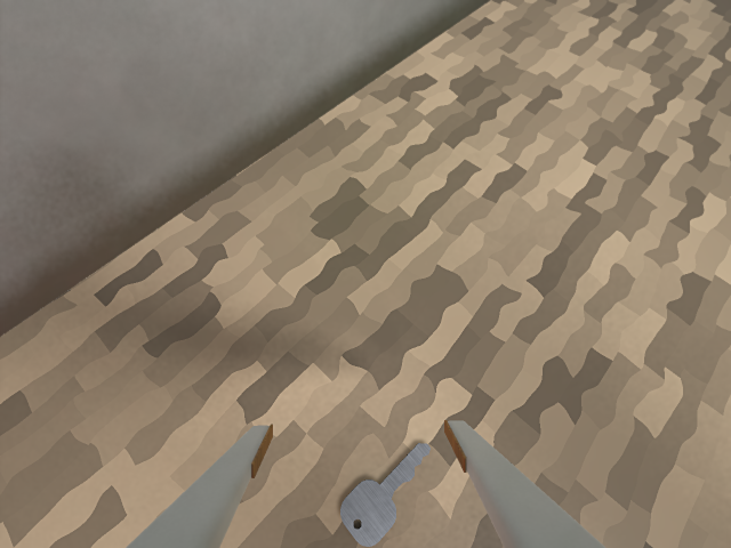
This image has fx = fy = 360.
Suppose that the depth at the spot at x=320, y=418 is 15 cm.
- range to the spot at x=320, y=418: 15 cm.
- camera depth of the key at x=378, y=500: 13.6 cm.
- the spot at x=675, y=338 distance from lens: 17.2 cm.
